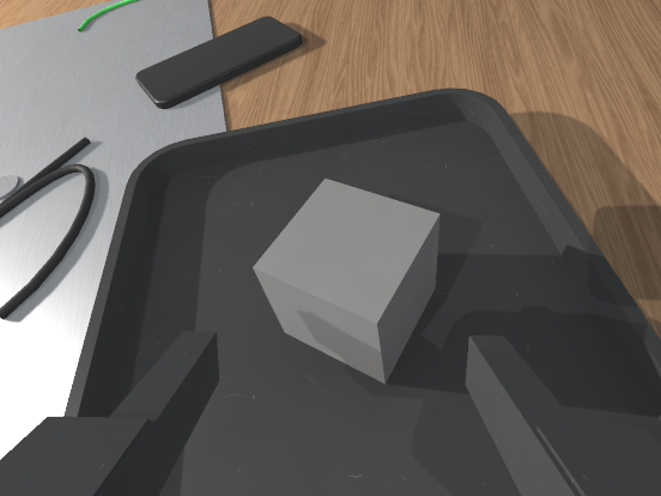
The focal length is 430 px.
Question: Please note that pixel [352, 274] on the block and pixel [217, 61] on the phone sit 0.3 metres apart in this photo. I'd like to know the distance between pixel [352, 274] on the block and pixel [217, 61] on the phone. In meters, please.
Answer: 0.3 metres

